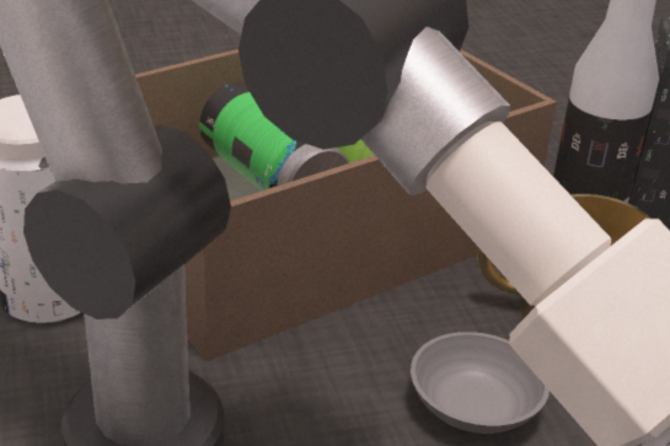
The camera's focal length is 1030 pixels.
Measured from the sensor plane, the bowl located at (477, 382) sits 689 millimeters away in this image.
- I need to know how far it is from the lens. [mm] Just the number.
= 689
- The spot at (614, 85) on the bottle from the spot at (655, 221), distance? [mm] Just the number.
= 363
